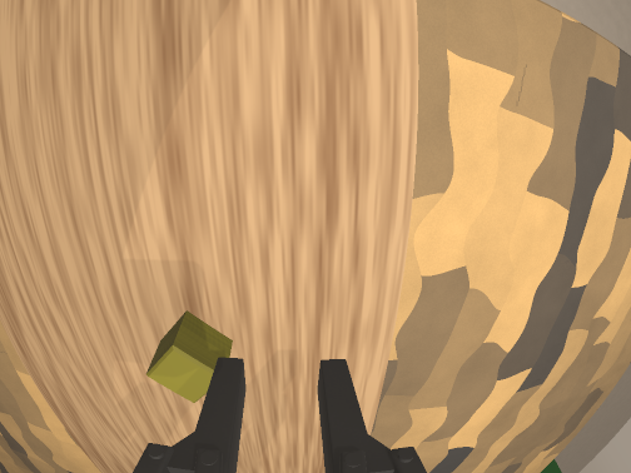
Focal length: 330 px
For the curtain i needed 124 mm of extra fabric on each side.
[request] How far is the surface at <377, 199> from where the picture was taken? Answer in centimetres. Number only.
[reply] 13.2
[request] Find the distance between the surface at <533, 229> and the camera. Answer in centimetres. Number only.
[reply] 14.6
